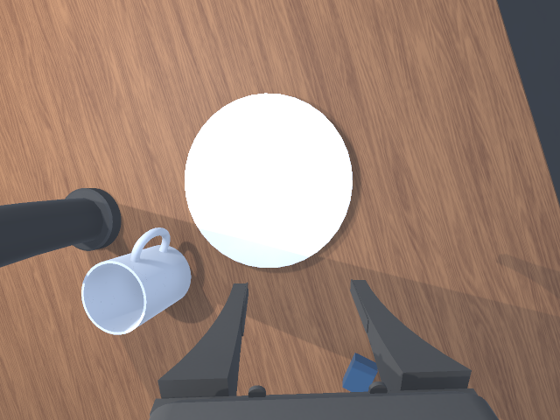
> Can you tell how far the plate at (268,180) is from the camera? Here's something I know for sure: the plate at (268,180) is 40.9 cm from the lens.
The answer is 40.9 cm.
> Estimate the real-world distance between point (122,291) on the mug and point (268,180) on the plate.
It comes to 24.3 cm.
